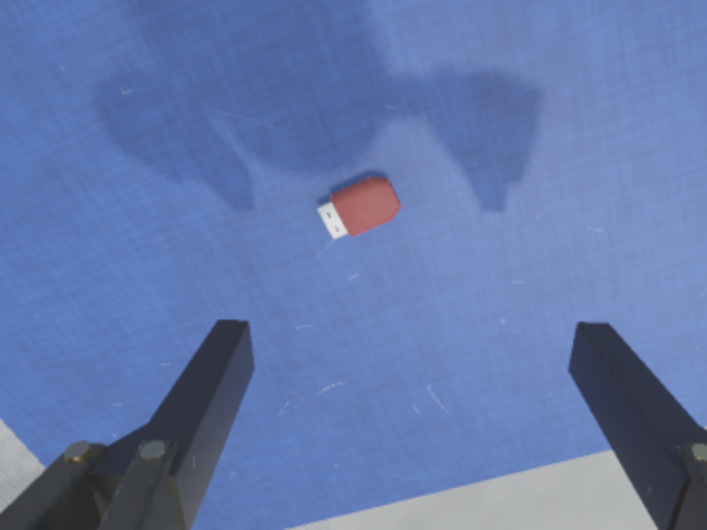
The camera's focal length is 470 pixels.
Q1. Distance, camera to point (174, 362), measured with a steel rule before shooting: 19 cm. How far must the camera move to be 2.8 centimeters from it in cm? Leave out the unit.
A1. 16.2

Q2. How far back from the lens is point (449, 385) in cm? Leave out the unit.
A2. 18.8

